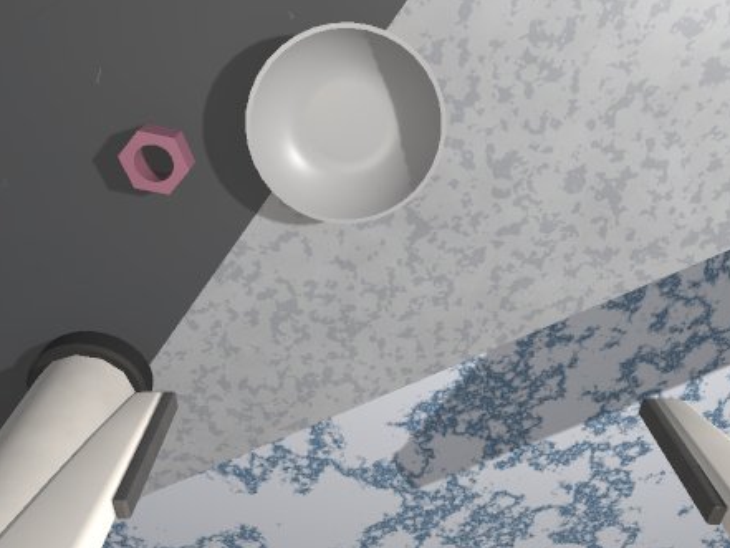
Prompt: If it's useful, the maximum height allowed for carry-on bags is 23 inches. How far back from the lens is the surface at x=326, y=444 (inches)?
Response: 57.4 inches

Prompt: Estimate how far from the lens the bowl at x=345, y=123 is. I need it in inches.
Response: 14.4 inches

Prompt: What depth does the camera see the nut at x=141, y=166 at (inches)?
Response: 14.3 inches

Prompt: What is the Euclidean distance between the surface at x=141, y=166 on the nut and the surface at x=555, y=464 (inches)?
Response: 59.2 inches

